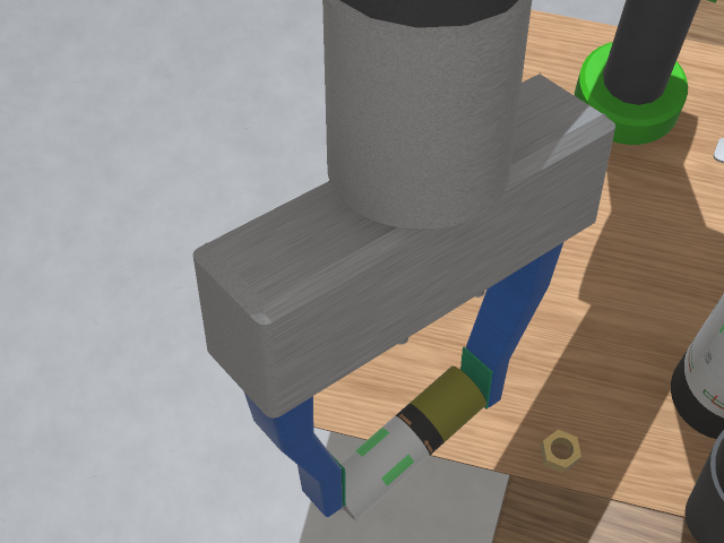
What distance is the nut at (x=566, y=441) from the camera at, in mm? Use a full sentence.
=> The nut at (x=566, y=441) is at a depth of 808 mm.
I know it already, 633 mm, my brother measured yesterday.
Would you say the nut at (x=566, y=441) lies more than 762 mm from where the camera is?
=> No
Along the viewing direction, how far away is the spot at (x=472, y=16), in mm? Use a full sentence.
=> The spot at (x=472, y=16) is at a depth of 209 mm.
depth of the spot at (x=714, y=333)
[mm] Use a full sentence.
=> Seen from the camera, the spot at (x=714, y=333) lies at a depth of 575 mm.
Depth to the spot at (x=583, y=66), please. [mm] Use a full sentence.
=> The depth at the spot at (x=583, y=66) is 739 mm.
